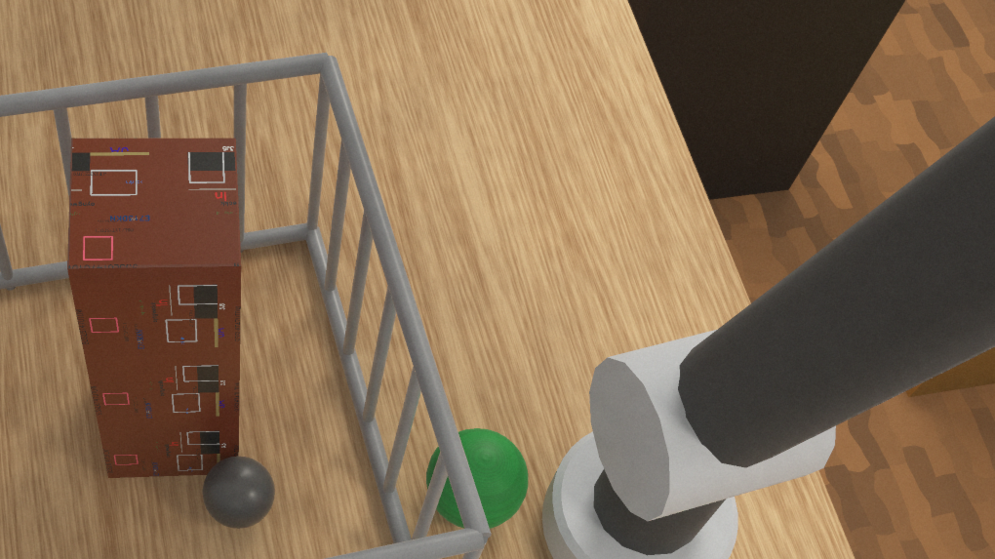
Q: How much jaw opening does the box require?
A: About 73 mm.
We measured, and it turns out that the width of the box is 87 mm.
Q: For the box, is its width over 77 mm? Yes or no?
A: Yes.
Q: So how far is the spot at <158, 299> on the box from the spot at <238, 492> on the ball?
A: About 186 mm.
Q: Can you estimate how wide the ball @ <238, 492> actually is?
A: About 46 mm.
